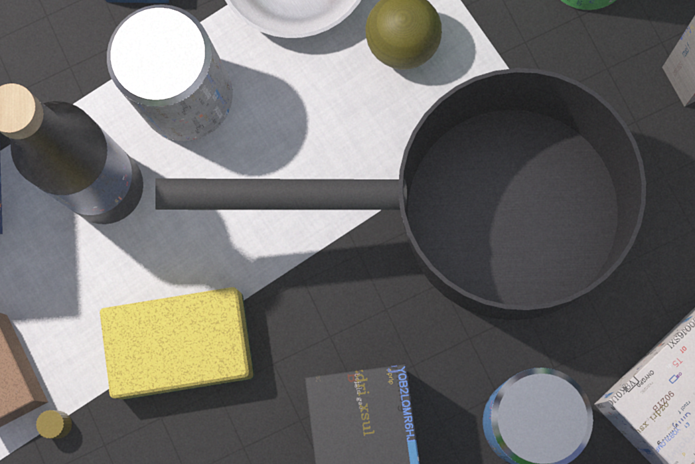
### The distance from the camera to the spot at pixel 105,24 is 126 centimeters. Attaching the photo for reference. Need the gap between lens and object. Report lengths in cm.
I'll go with the given 126cm.

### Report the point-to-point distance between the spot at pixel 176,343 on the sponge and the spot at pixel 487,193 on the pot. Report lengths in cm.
I get 32.3cm.

